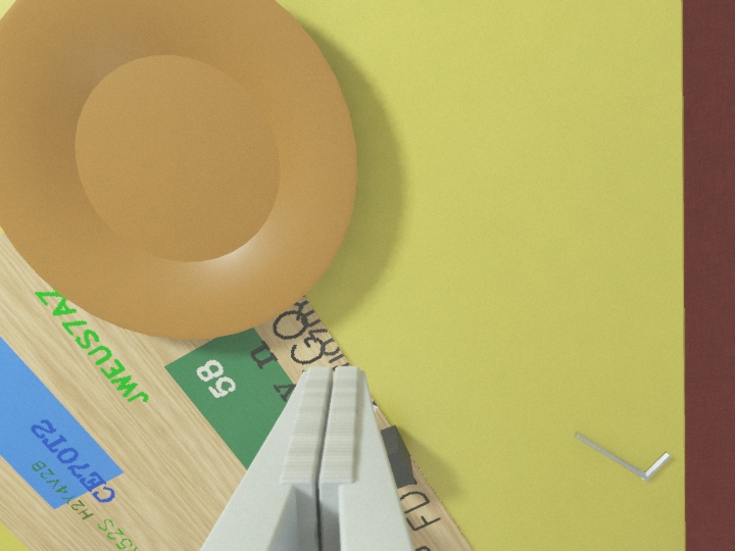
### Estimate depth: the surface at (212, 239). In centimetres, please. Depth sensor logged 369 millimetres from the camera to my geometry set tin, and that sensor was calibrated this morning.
The camera is 24.4 cm from the surface at (212, 239).

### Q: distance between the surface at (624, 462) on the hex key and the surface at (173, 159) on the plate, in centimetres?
The distance is about 31 cm.

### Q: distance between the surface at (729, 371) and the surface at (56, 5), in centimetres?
About 144.9 cm apart.

